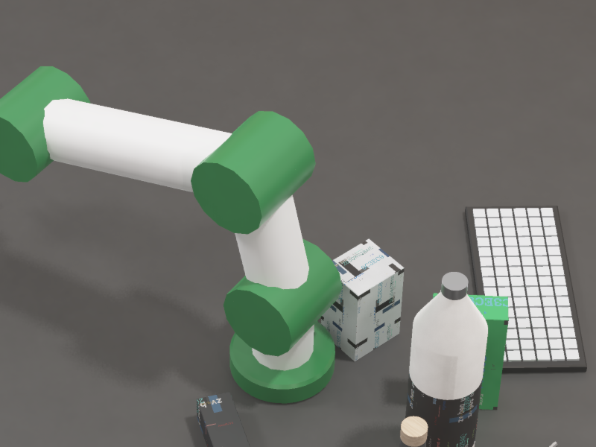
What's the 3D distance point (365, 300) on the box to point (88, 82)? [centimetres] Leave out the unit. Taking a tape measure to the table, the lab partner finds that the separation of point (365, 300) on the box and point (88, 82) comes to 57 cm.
57
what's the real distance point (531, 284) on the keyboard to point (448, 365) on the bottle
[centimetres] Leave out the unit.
34
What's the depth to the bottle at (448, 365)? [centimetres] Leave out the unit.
193
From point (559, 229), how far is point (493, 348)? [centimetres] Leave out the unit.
30
